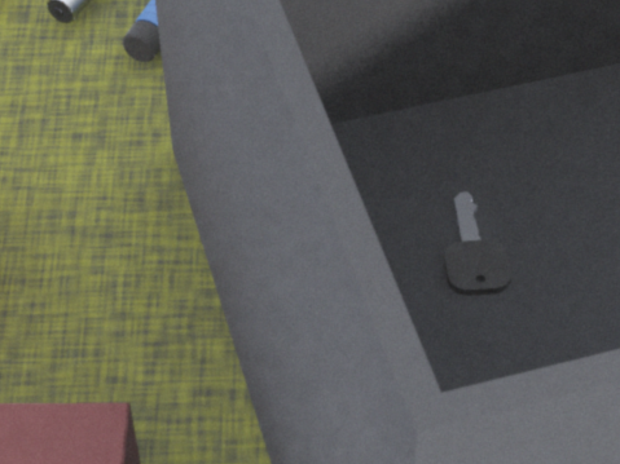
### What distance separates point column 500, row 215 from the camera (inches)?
25 in

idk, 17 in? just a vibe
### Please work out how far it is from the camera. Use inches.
25 in

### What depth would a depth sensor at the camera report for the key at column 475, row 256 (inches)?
24 in

